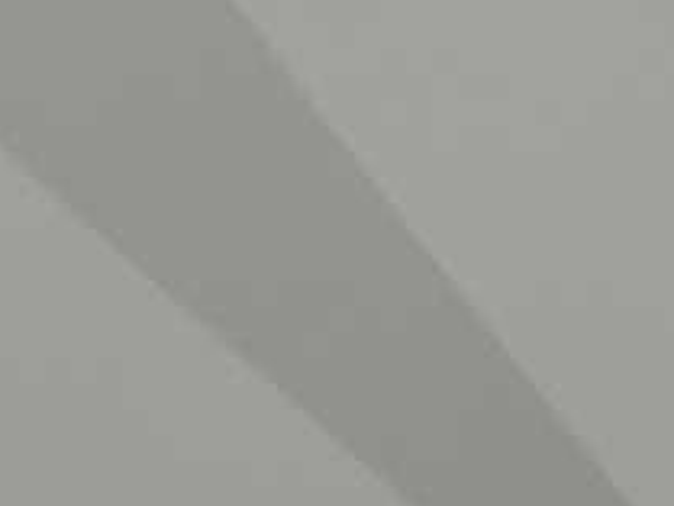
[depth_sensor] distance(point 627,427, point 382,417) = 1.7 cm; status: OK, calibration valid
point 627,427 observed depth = 13.7 cm
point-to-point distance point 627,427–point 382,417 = 1.7 cm
